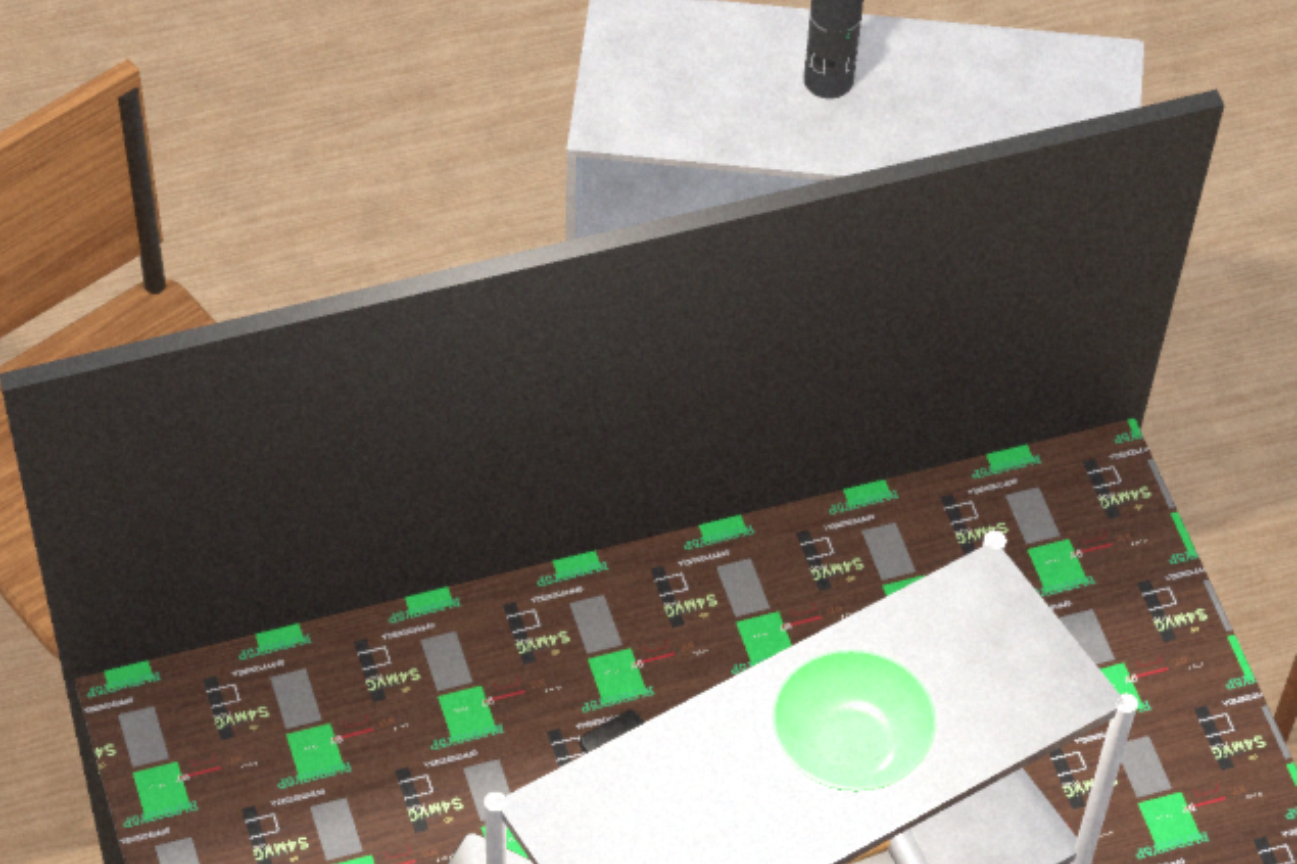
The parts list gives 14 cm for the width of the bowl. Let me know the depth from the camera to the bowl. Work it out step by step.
Real size = 14.0 cm (your figure)
Edges: (773, 721), (936, 721)
Size in pixels = 936 − 773 = 163 px
Focal length ≈ 3520 px
Depth = focal length × real size ÷ size in pixels = 3520 × 14.0 ÷ 163 = 302.3 cm
